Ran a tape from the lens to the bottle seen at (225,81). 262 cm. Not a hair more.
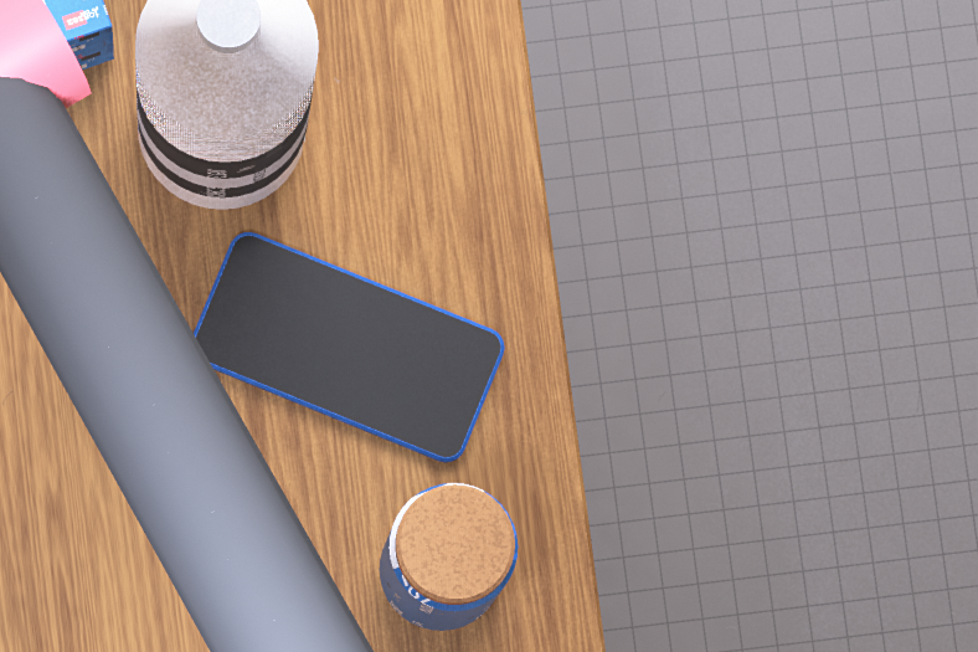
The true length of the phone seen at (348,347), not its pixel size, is 15 cm.
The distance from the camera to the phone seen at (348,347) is 287 cm.
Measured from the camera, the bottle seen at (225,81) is 262 cm away.
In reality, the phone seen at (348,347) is 7 cm wide.
